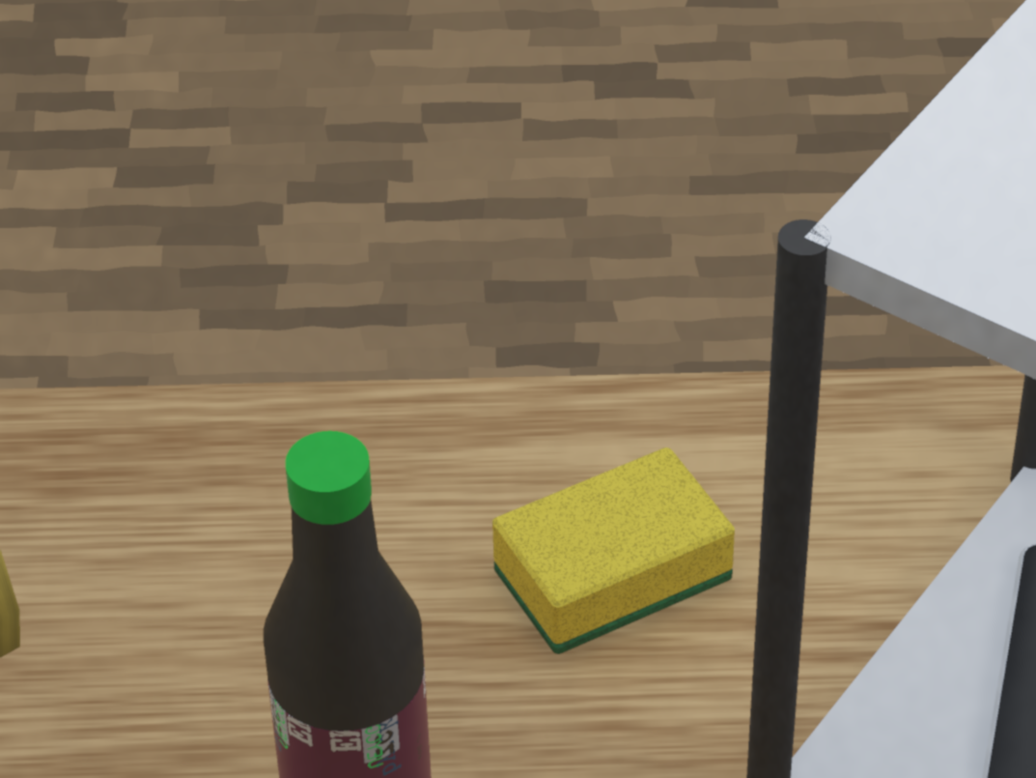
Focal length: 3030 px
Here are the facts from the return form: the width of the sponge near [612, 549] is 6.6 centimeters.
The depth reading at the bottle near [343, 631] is 111.2 centimeters.
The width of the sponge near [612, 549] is 6.6 centimeters.
